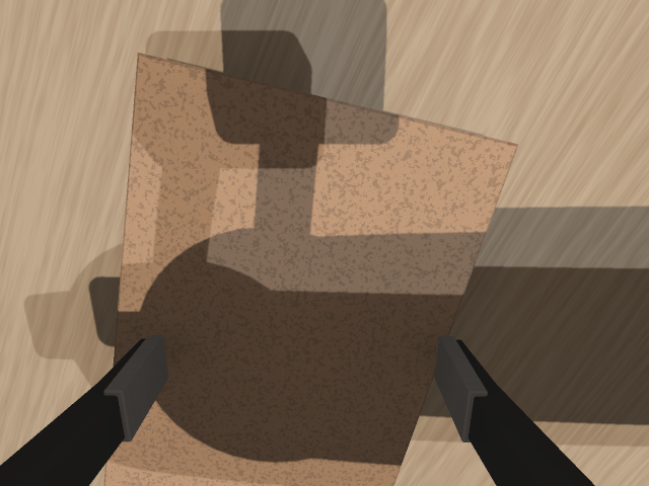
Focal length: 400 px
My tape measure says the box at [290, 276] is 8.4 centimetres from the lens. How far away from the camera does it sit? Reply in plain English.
The camera sees the box at [290, 276] at a depth of 8.4 centimetres.
